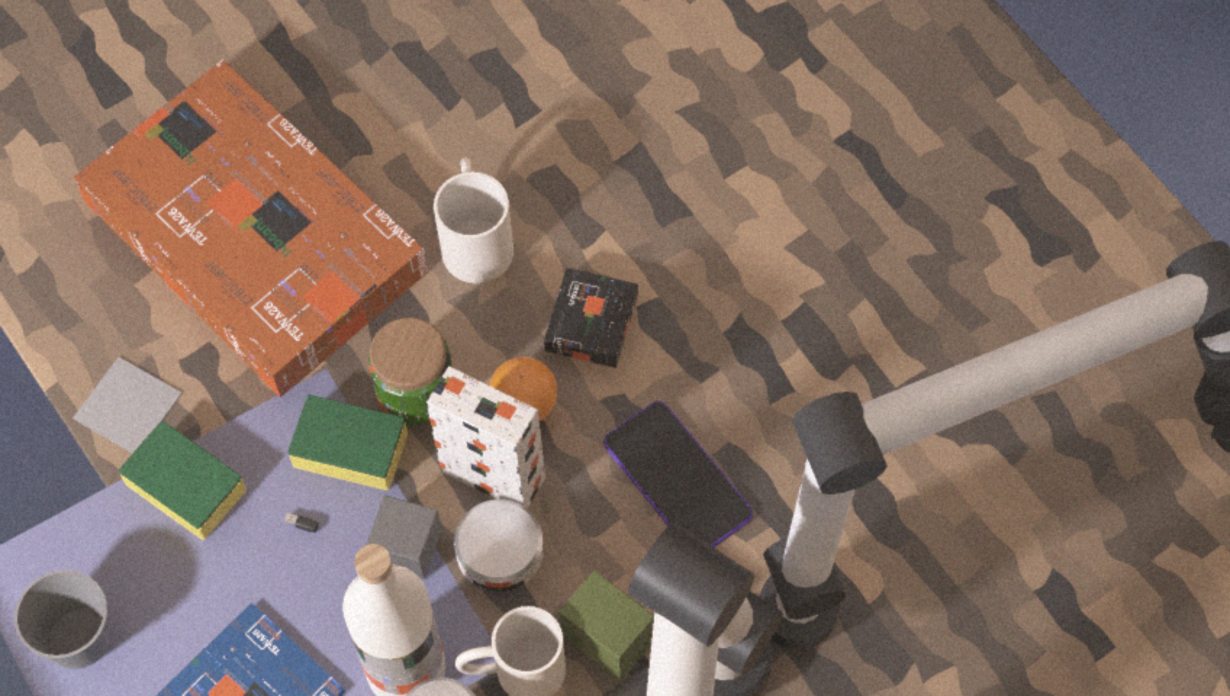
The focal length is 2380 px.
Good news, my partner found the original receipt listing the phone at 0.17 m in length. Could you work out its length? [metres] 0.17 m.
